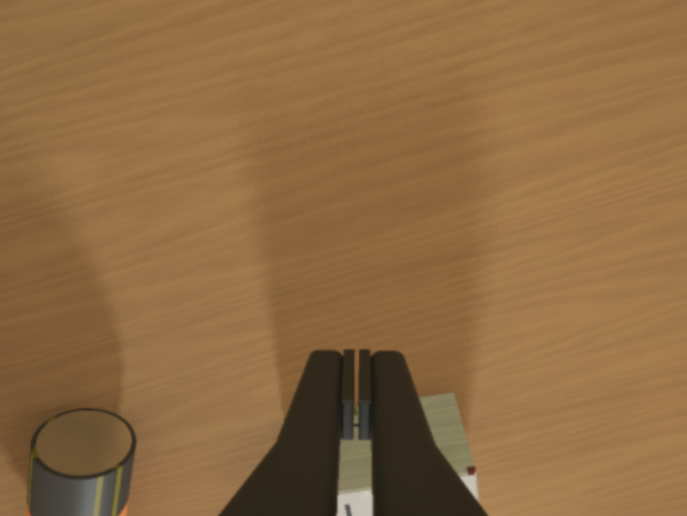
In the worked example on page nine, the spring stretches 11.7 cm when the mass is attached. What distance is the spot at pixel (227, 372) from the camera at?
Roughly 24.5 cm from the viewpoint.

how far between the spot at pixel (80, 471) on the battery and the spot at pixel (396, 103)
Around 15.1 cm, point to point.

